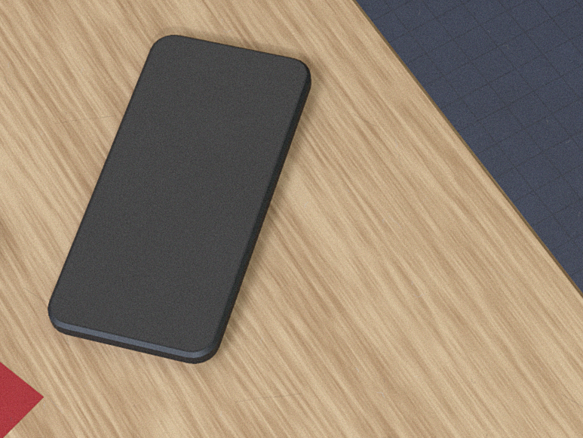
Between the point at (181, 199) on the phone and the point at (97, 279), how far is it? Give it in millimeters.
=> 47
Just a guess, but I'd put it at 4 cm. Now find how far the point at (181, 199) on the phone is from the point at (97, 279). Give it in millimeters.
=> 47
